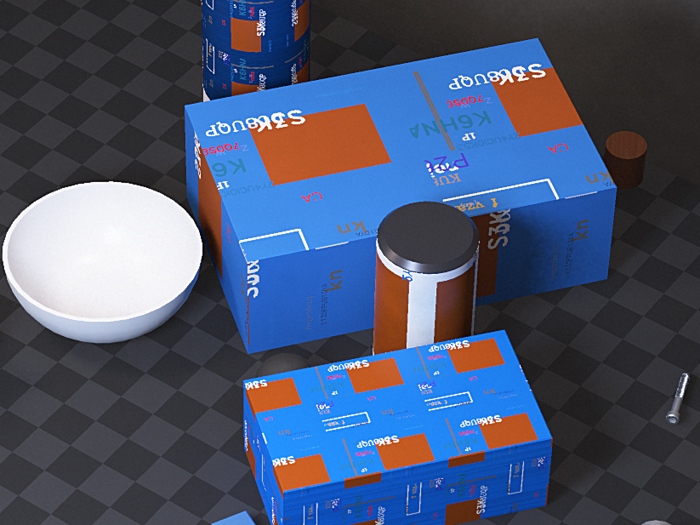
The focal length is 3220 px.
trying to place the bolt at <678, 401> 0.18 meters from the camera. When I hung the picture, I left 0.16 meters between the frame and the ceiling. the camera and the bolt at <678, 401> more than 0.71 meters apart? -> yes
